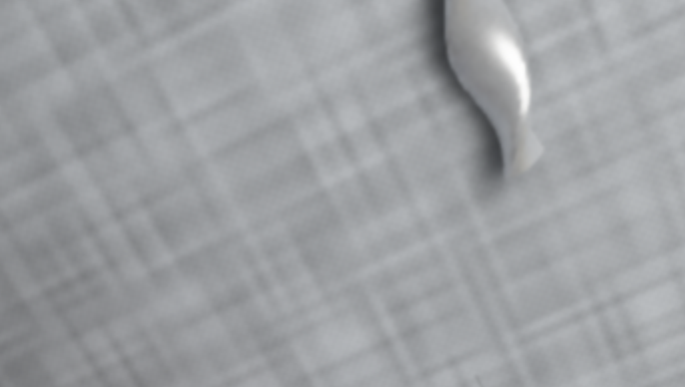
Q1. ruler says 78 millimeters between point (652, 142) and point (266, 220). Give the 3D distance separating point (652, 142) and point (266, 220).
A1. 78 millimeters

